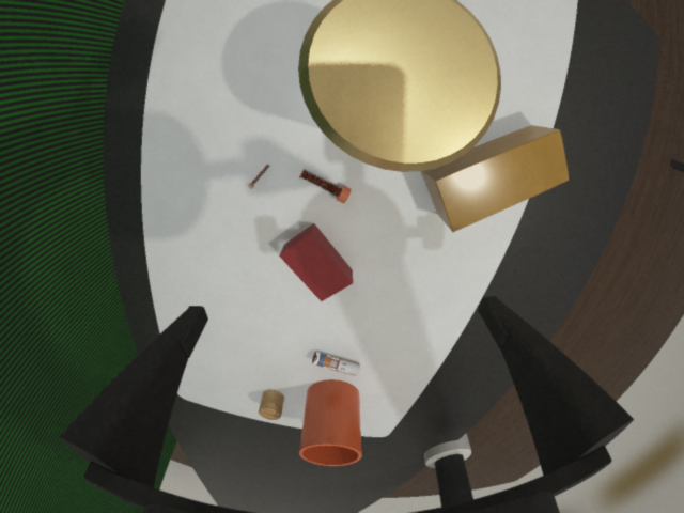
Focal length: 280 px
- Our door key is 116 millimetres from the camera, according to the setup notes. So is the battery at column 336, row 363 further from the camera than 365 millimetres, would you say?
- No
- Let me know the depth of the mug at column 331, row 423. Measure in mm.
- 258 millimetres
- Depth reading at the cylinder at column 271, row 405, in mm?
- 304 millimetres
